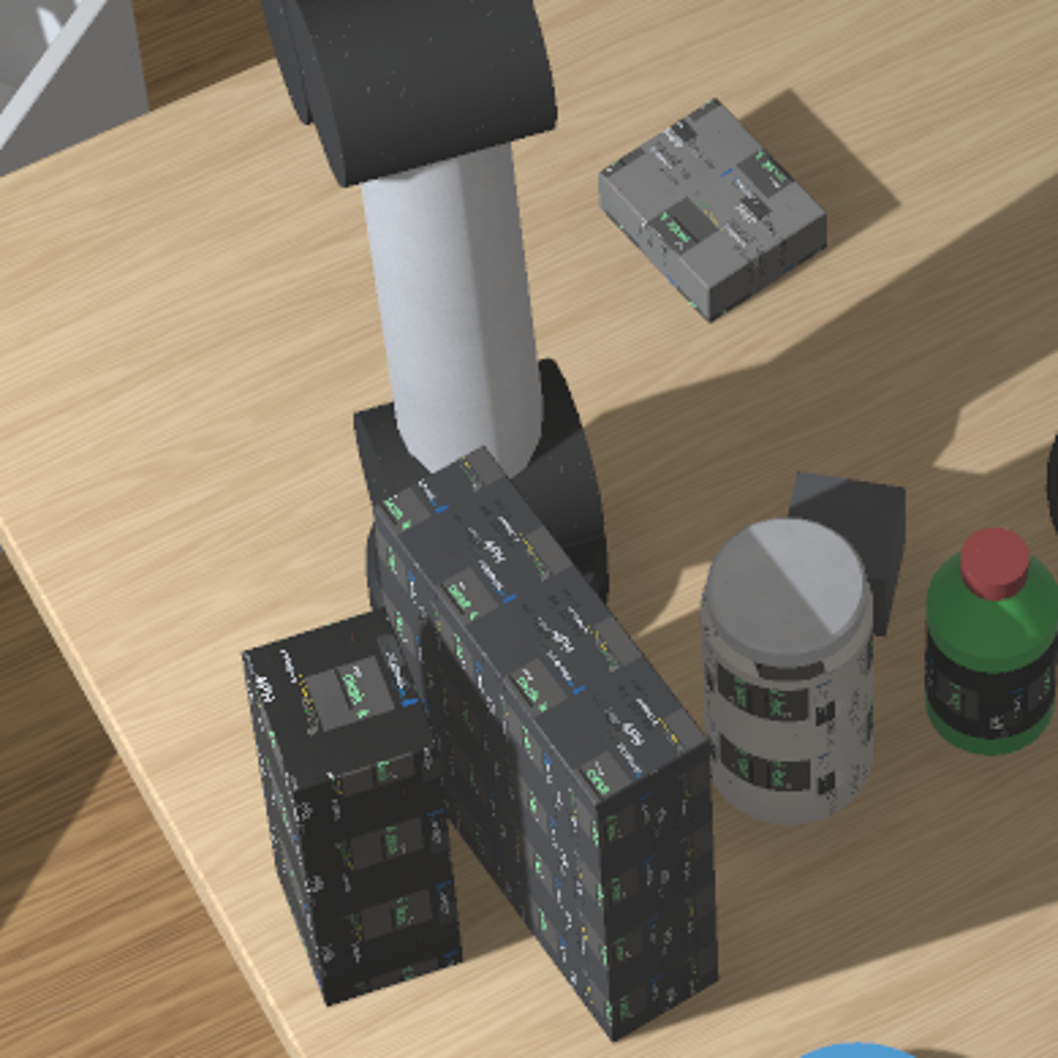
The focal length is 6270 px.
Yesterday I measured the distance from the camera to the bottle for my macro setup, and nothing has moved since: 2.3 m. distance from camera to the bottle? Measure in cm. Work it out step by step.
Depth ≈ 230.0 cm (from the question)
There's nothing to calculate: the depth is 230.0 cm.
